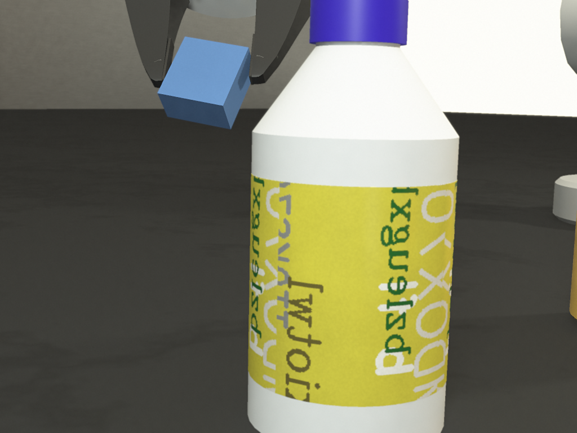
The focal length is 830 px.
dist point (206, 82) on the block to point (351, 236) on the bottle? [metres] 0.147
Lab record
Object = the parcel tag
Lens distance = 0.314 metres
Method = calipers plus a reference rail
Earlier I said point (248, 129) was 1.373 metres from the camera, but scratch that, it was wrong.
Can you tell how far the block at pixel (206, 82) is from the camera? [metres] 0.353
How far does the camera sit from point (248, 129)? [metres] 2.225
